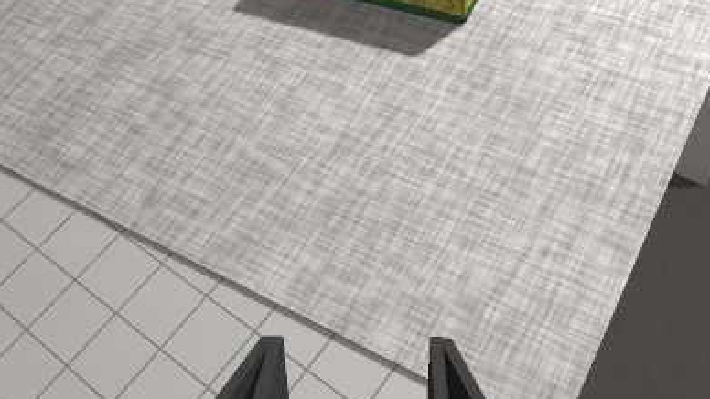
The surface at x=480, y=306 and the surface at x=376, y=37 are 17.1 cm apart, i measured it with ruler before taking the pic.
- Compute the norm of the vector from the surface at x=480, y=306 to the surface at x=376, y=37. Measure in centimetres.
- 17.1 cm
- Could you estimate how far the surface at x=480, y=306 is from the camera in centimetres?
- 29.3 cm
